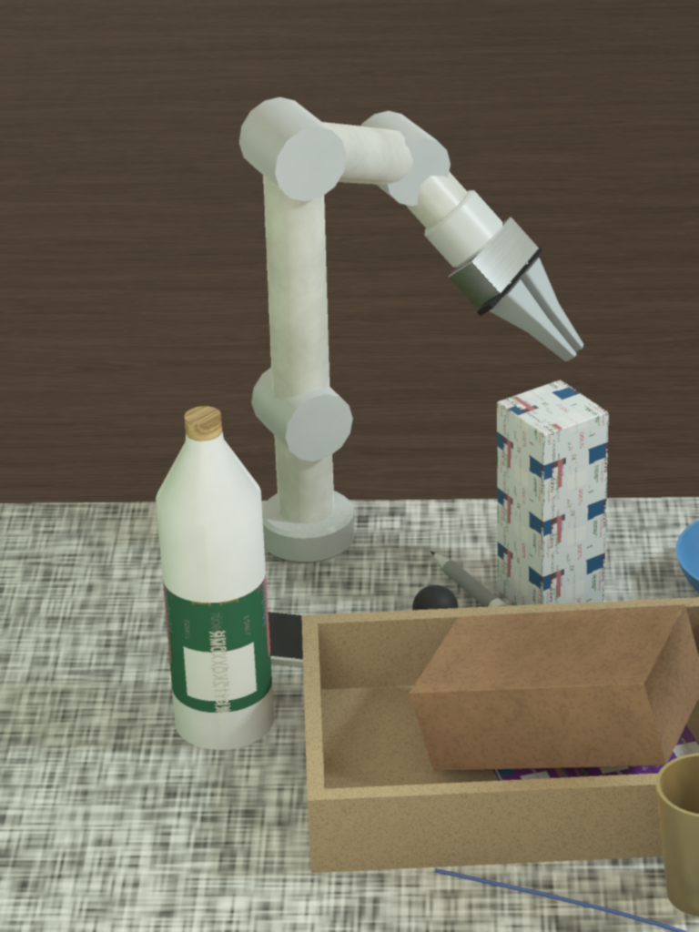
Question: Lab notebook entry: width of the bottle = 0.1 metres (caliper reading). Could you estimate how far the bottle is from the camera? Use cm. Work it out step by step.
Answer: Real size = 10.0 cm (from the question)
Edges: (163, 581), (264, 574)
Size in the image = sqrt((264 - 163)^2 + (581 - 574)^2) = 101 px
Focal length: about 2530 px
Distance = focal length * real size / size in the image = 2530 * 10.0 / 101 = 250.5 cm
